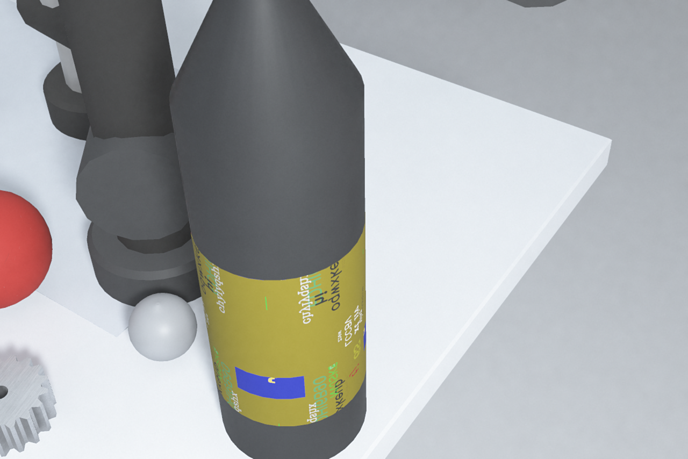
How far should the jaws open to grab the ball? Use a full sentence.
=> In reality, the ball is 4.2 centimetres wide.
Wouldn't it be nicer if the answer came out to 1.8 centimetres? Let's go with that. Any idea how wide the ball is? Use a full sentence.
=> Measured across, the ball comes to 4.2 centimetres.
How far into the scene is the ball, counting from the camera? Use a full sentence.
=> The range from the camera to the ball is 61.4 centimetres.
